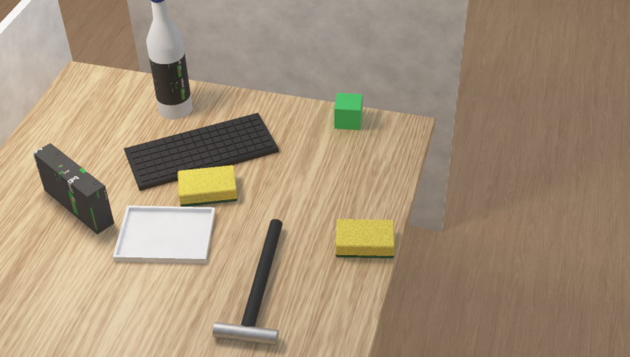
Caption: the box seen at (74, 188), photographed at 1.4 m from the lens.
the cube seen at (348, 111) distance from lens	1.59 m
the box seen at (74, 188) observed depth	1.4 m
